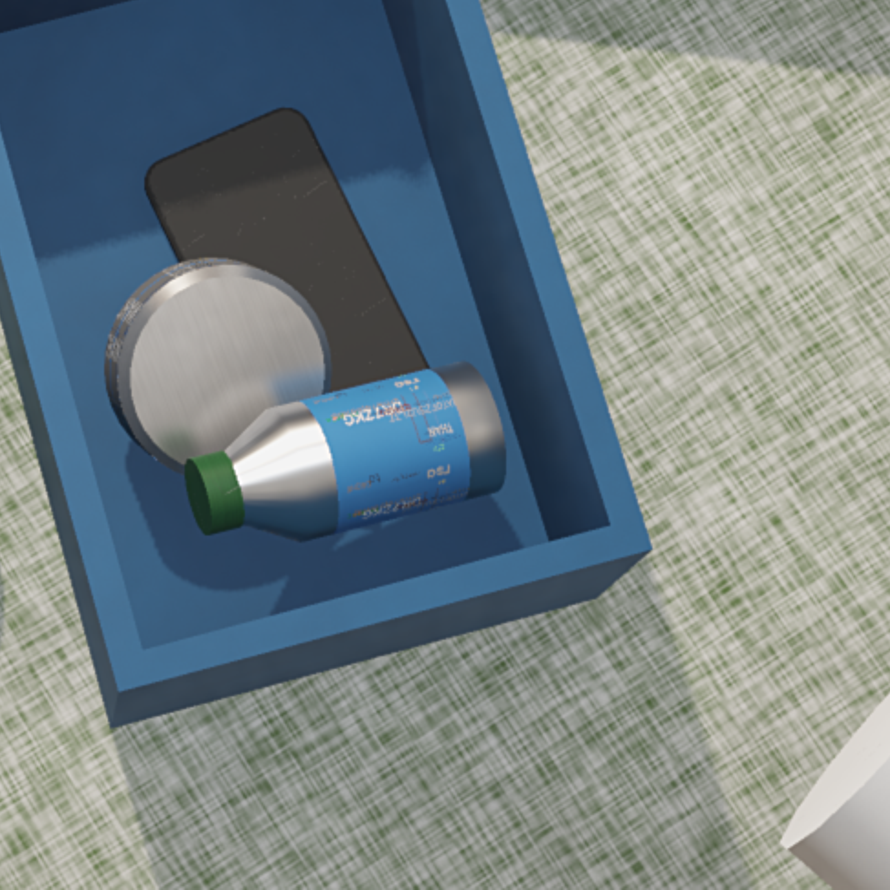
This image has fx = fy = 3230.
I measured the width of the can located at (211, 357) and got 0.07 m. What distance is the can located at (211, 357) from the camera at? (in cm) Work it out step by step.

True span ≈ 7.0 cm (given)
Edges: (112, 406), (305, 297)
Apparent span = sqrt((305 - 112)^2 + (406 - 297)^2) = 222 px
Depth = focal length * true span / apparent span = 3230 * 7.0 / 222 = 101.8 cm
